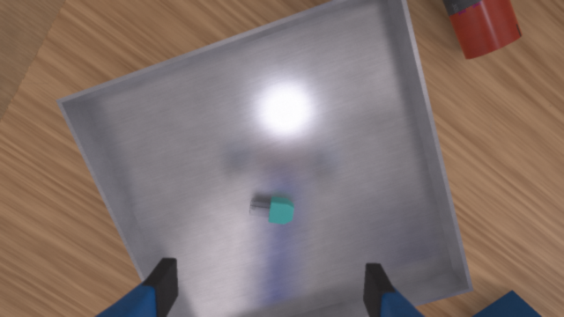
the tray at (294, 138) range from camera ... 24 centimeters.
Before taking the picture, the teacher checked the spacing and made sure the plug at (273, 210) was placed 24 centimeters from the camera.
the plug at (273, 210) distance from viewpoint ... 24 centimeters.
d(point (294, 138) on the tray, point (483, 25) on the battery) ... 14 centimeters.
